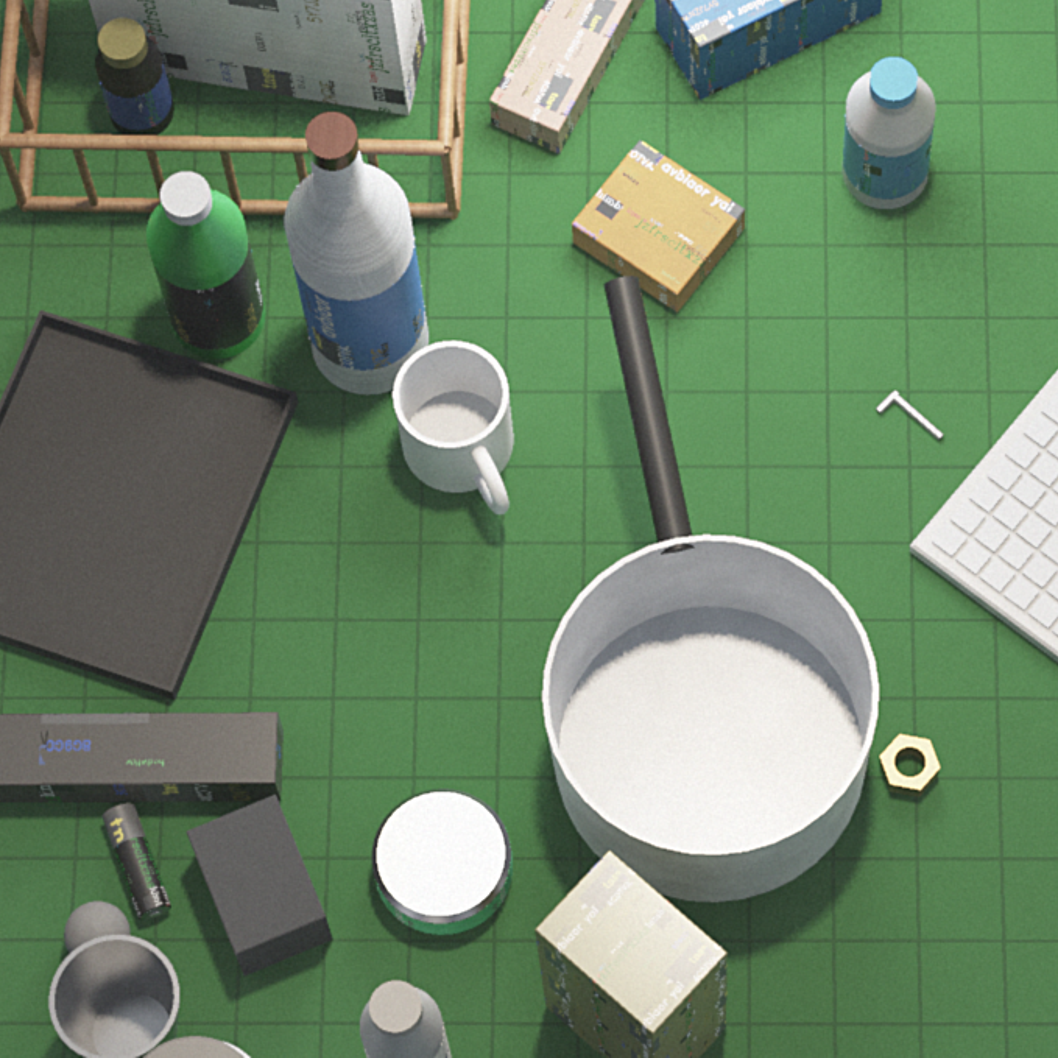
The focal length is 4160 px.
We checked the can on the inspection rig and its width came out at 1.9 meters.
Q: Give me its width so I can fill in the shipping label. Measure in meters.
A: It looks closer to 0.08 meters, so I'd double-check that 1.9 meters.
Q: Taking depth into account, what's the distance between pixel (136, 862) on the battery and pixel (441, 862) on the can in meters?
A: 0.19 meters
